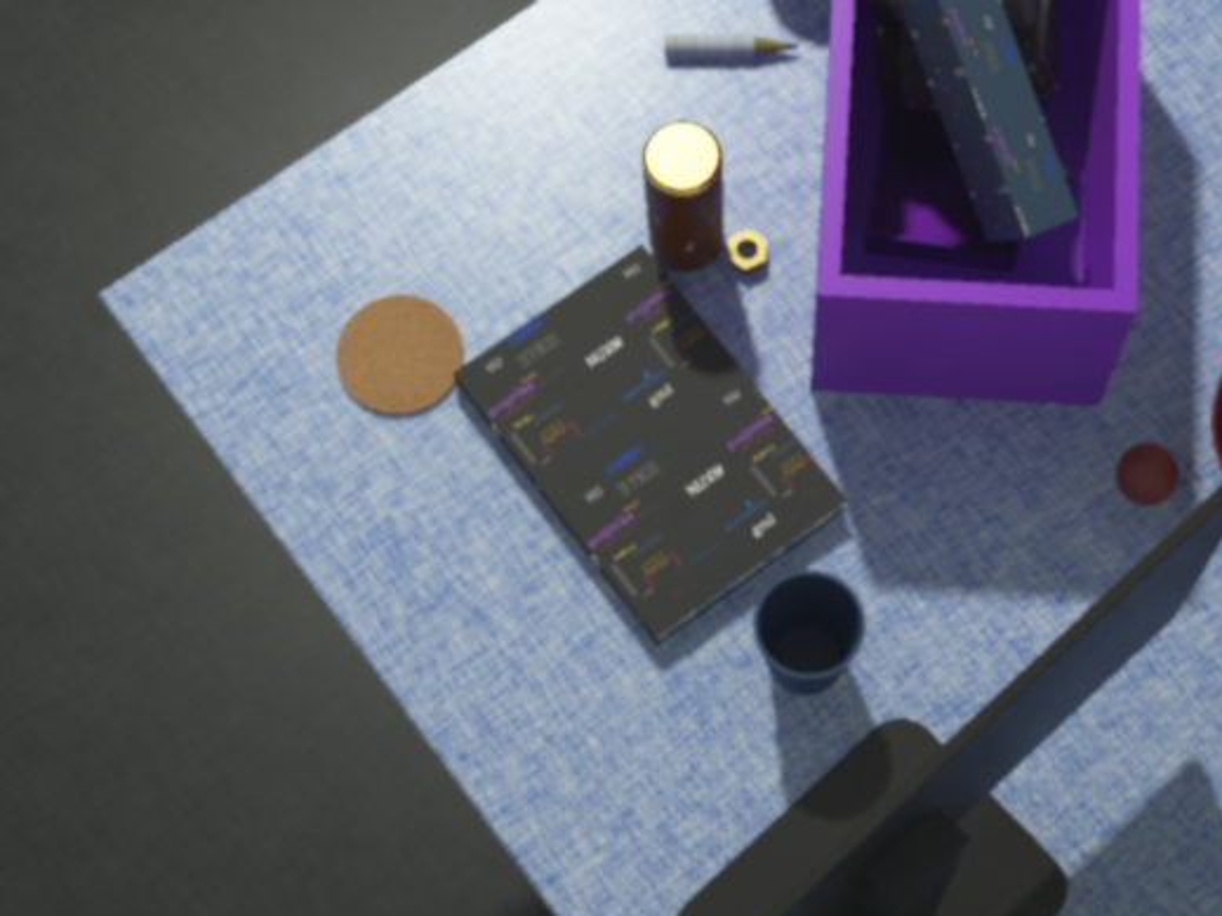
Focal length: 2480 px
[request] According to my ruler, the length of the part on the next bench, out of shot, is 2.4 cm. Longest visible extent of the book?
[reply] around 24 cm
